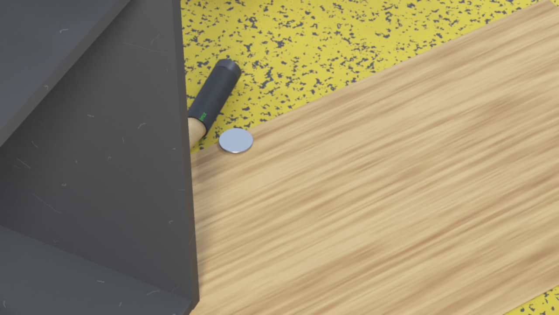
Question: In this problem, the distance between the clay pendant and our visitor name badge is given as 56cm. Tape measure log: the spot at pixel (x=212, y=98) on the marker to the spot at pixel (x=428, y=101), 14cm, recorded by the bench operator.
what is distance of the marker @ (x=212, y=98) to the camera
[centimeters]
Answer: Depth: 96.1 centimetres.

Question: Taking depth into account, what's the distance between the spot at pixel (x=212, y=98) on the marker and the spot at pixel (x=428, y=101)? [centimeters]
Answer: From what you told me, 14 centimetres.

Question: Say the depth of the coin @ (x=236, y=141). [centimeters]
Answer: The depth is 95.6 centimetres.

